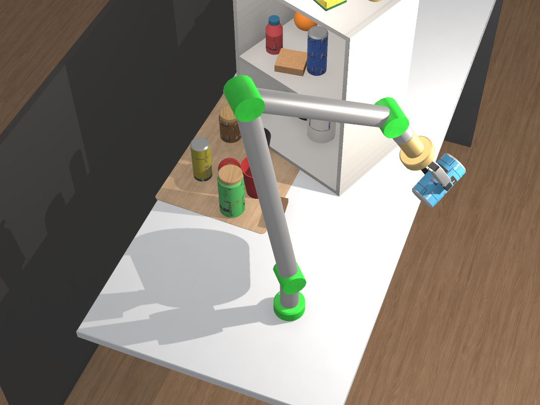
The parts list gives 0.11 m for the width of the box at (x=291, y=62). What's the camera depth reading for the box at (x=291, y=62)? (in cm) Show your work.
Real size = 11.0 cm (given)
Edges: (276, 59), (306, 64)
Size in the image = √((306 - 276)² + (64 - 59)²) = 30 px
Focal length ≈ 940 px
Depth = focal length · real size / size in the image = 940 · 11.0 / 30 = 344.7 cm
